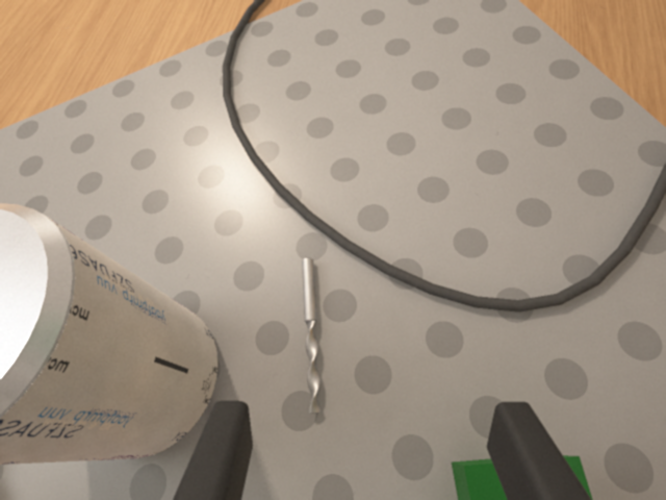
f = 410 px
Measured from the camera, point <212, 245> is 9.3 in away.
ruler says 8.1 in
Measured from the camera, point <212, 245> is 8.1 in away.
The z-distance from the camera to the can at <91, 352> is 4 in.
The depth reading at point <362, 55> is 9.8 in.
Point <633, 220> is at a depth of 7.1 in.
